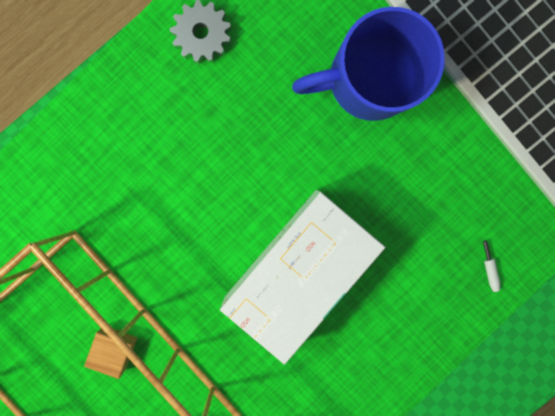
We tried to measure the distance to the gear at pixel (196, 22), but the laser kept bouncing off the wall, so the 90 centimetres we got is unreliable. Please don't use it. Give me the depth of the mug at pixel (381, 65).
69.4 centimetres.
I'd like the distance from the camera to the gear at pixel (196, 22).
67.5 centimetres.
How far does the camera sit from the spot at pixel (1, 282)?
61.6 centimetres.
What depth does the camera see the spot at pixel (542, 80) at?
68.2 centimetres.
